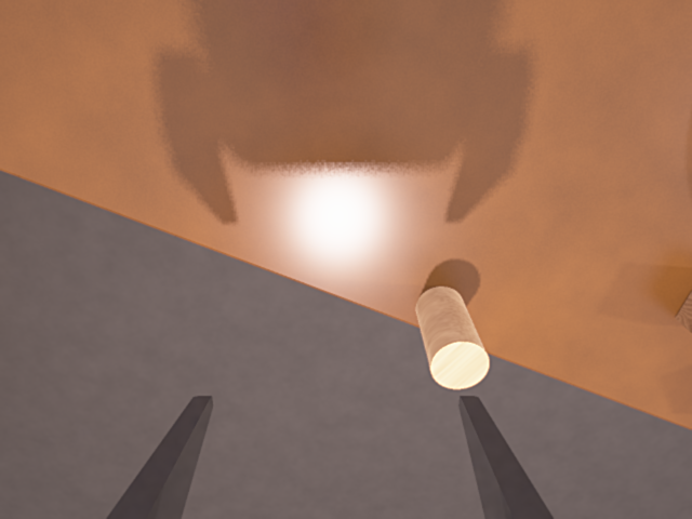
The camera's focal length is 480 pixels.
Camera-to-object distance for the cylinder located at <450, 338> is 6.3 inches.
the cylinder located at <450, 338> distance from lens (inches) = 6.3
